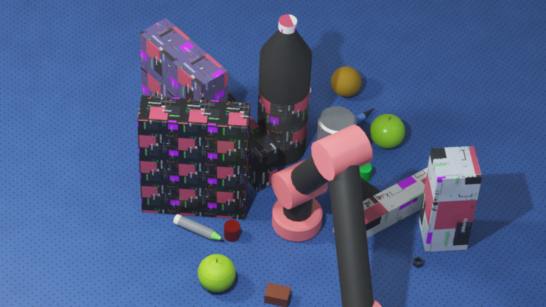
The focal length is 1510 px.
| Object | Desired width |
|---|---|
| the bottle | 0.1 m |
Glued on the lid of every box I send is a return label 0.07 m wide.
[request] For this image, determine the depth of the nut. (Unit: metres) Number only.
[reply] 2.54
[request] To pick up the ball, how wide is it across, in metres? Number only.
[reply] 0.05
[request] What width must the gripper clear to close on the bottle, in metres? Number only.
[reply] 0.09
